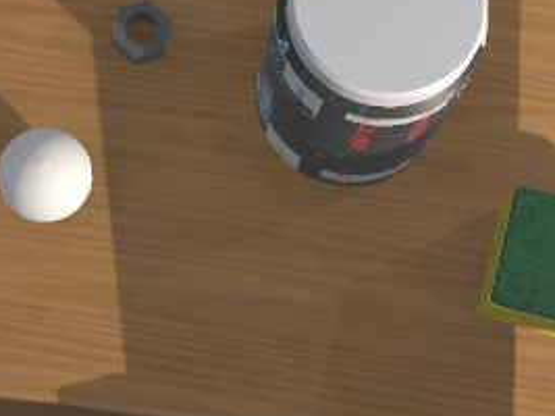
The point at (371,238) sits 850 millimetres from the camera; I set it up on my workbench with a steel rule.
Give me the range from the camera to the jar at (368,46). About 722 millimetres.
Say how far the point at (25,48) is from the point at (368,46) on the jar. About 206 millimetres.
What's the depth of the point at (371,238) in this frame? 850 millimetres.
